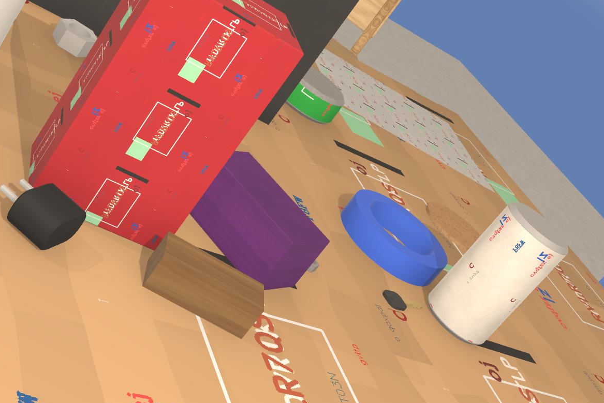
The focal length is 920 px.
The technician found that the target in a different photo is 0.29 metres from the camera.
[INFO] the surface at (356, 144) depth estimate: 1.09 metres
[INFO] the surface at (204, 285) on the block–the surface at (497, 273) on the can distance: 0.31 metres
